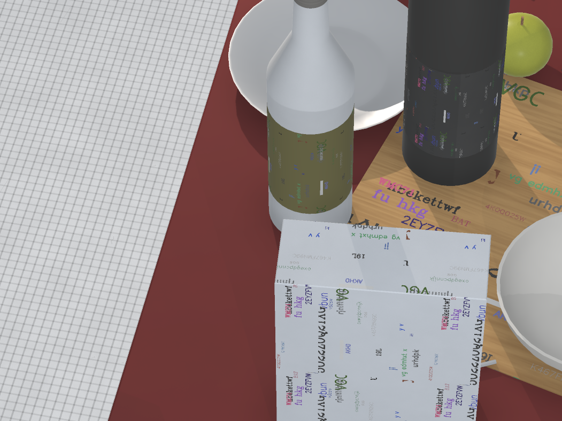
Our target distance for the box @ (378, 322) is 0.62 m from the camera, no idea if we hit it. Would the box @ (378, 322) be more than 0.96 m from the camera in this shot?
Yes.
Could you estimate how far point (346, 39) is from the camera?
It's 2.48 m away.
